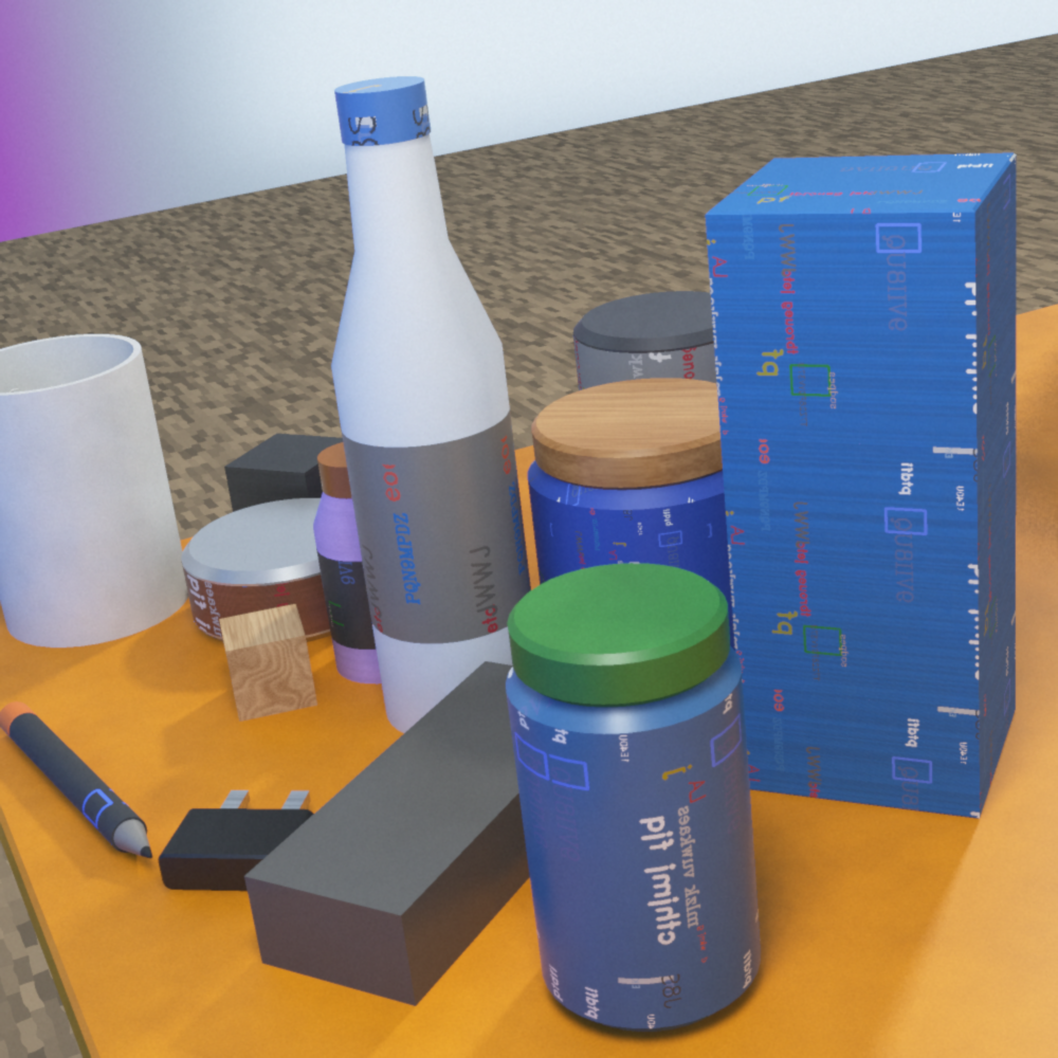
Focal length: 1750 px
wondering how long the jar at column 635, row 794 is 126 mm
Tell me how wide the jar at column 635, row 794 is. 61 mm
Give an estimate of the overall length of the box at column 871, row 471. 207 mm
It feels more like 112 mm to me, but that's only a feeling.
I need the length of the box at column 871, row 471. 207 mm
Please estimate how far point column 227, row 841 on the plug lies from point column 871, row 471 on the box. 236 mm
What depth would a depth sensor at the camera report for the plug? 564 mm
